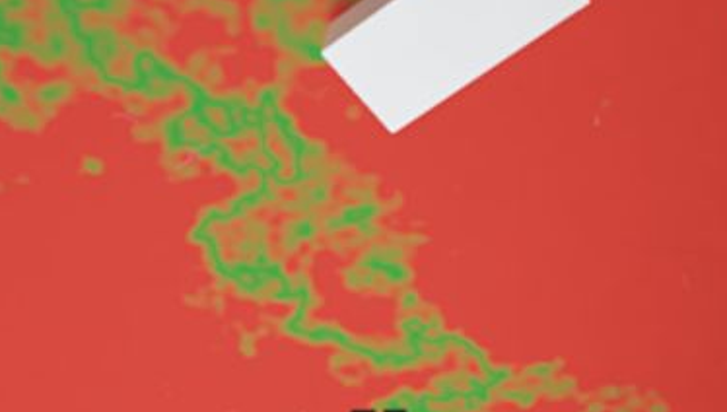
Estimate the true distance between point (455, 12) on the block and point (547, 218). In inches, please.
Approximately 2.7 in.
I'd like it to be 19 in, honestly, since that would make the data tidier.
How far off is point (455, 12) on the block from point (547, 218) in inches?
Approximately 2.7 in.
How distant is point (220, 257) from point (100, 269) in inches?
Approximately 1.3 in.
